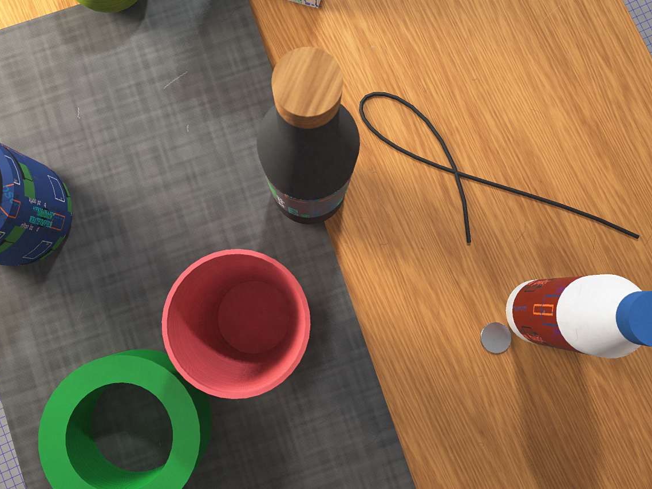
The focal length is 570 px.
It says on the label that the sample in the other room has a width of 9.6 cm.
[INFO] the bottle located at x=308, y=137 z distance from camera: 26.4 cm
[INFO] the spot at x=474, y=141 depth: 47.5 cm
